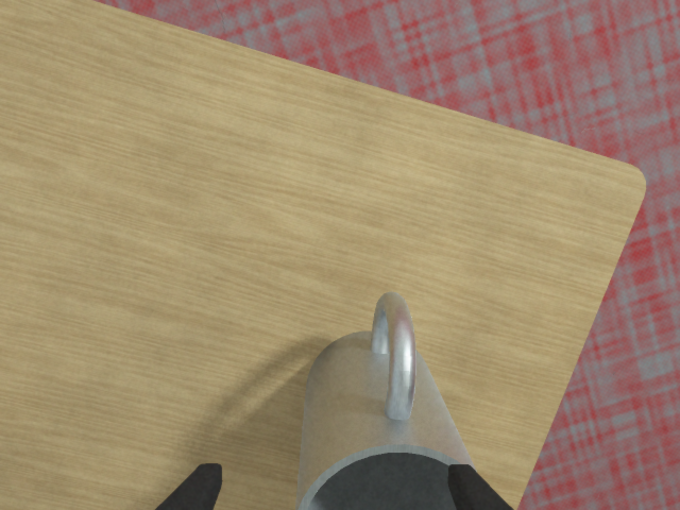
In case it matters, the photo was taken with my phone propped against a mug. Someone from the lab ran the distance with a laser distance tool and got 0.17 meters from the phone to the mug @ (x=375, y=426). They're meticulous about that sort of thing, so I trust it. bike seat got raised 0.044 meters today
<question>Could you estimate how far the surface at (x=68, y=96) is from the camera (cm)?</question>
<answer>about 23.1cm</answer>
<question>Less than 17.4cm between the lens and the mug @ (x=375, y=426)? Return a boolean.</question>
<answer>true</answer>
